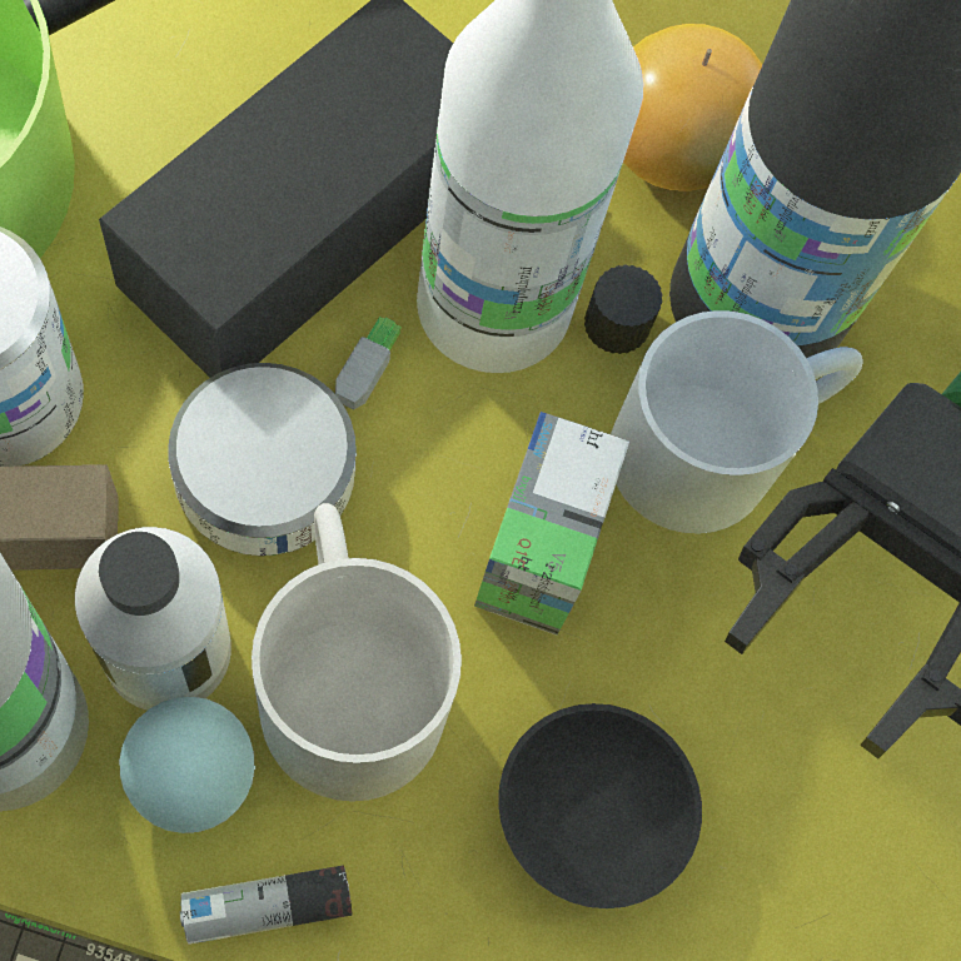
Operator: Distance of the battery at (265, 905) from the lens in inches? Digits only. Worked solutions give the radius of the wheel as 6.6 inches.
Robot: 26.3
